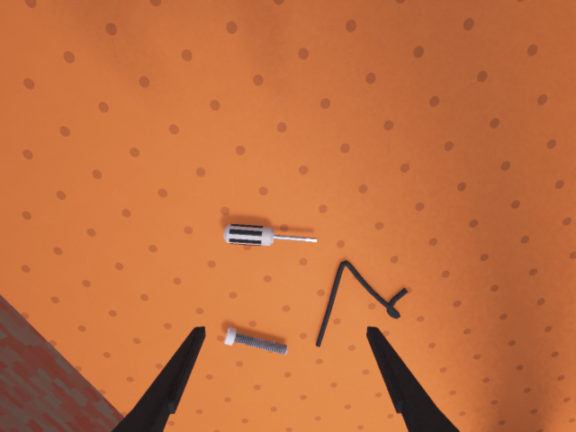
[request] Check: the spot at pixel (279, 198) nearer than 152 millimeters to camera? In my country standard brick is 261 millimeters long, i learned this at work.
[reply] No
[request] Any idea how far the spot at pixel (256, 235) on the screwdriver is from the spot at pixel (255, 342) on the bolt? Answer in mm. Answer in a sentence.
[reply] They're about 117 millimeters apart.
